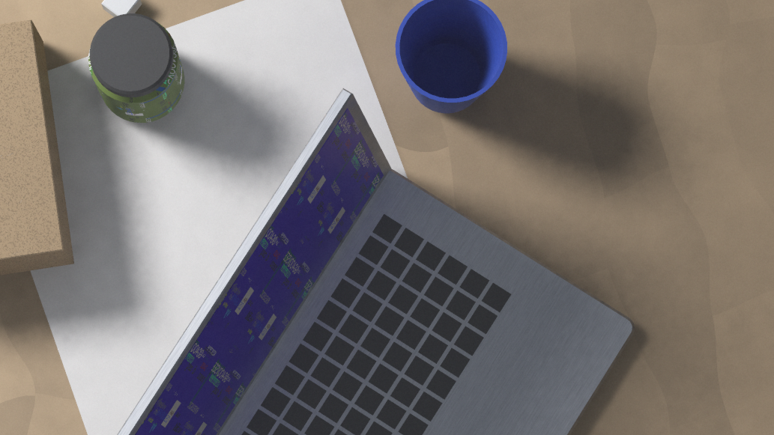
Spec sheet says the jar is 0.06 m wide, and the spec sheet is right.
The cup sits 1.97 m from the camera.
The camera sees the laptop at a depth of 1.92 m.
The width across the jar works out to 0.06 m.
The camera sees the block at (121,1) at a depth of 1.96 m.
